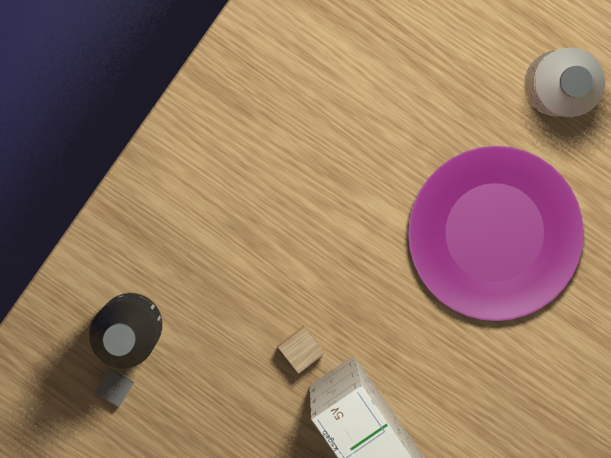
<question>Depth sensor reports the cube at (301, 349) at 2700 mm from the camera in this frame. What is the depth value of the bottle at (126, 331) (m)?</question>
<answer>The distance between the lens and the bottle at (126, 331) is 2.55 m.</answer>
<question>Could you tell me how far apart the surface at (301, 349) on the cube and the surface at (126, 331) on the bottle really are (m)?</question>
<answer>The Euclidean distance from the surface at (301, 349) on the cube to the surface at (126, 331) on the bottle measures 0.23 m.</answer>
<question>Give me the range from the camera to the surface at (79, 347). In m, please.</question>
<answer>Relative to the camera, the surface at (79, 347) sits at a depth of 2.73 m.</answer>
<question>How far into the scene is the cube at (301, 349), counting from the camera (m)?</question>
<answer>The distance from the camera to the cube at (301, 349) is 2.7 m.</answer>
